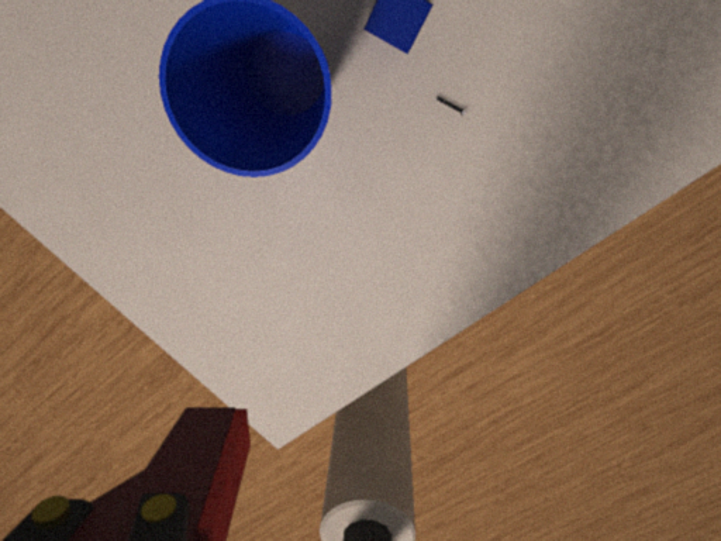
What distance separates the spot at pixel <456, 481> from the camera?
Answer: Depth: 1.512 metres.
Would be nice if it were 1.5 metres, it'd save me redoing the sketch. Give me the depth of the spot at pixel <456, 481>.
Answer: Roughly 1.512 metres from the viewpoint.
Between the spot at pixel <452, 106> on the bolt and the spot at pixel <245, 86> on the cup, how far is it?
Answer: Around 0.132 metres, point to point.
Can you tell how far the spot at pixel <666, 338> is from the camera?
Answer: Depth: 1.275 metres.
